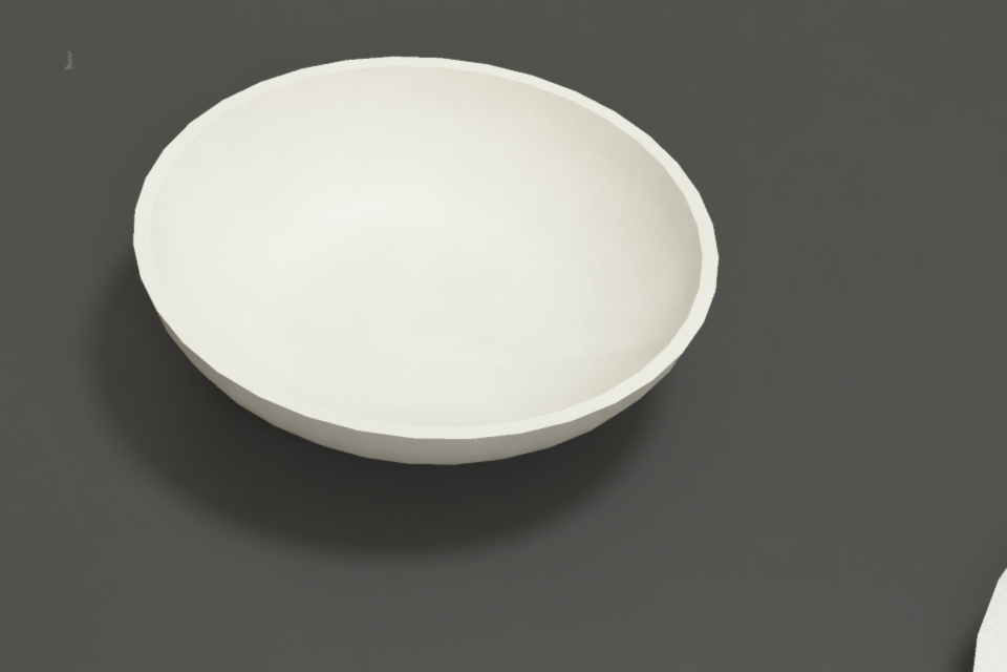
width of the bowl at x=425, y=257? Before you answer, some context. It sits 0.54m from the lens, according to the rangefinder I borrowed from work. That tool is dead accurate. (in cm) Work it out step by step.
Distance from the camera = 54.0 cm, as given
Opposite edges: (135, 251), (717, 270)
Apparent size = √((717 − 135)² + (270 − 251)²) = 582 px
Focal length ≈ 2900 px
Physical size = distance from the camera × apparent size ÷ focal length = 54.0 × 582 ÷ 2900 = 10.8 cm
